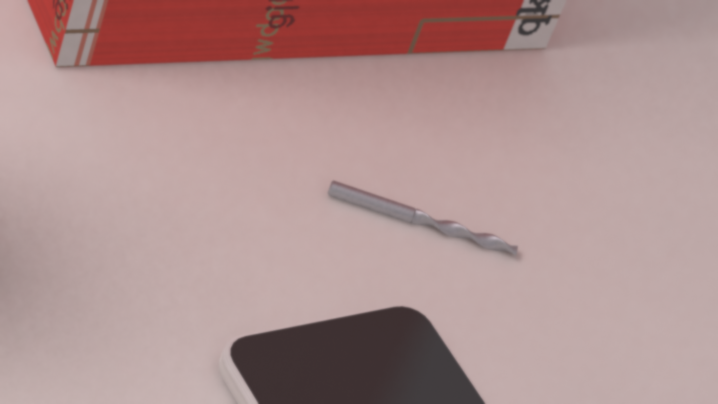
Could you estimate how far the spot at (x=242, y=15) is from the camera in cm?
about 90.3 centimetres
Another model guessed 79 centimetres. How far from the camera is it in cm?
about 90.3 centimetres
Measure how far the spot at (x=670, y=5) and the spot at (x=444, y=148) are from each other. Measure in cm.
about 15 centimetres
